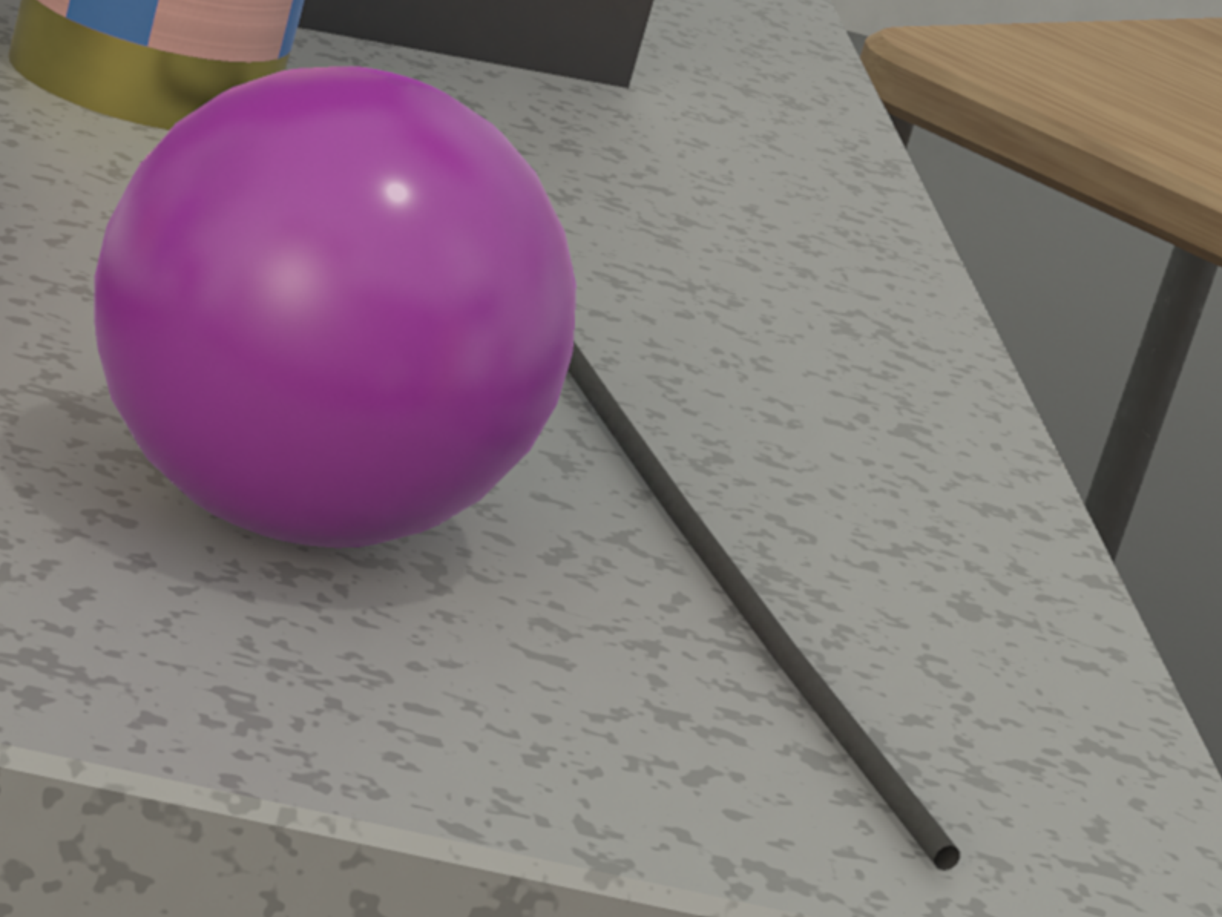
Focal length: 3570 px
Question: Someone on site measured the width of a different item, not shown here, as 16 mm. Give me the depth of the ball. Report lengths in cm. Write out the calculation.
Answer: Physical span ≈ 6.4 cm
Opposite edges: (165, 137), (503, 475)
Apparent span = √((503 - 165)² + (475 - 137)²) = 478 px
Distance from the camera = focal length × physical span / apparent span = 3570 × 6.4 / 478 = 47.8 cm
